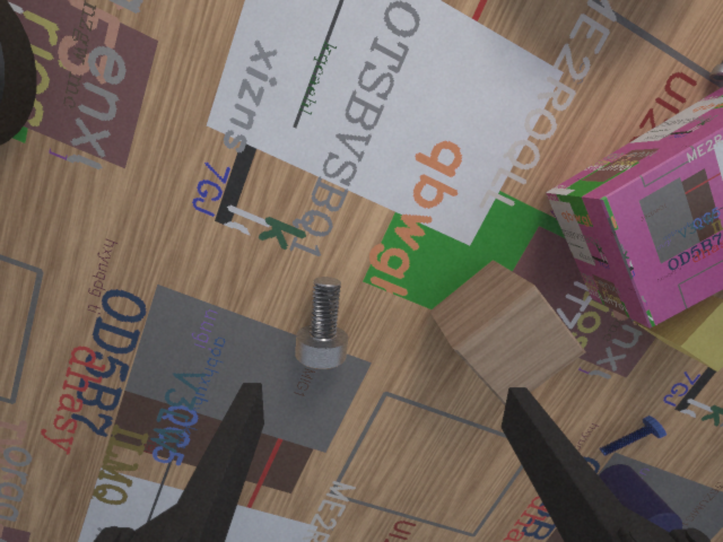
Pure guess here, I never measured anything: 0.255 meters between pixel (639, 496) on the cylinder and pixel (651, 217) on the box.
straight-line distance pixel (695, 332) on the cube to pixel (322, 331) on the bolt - 0.211 meters
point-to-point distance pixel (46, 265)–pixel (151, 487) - 0.167 meters
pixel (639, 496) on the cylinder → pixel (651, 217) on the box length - 0.206 meters
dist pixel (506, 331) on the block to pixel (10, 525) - 0.366 meters
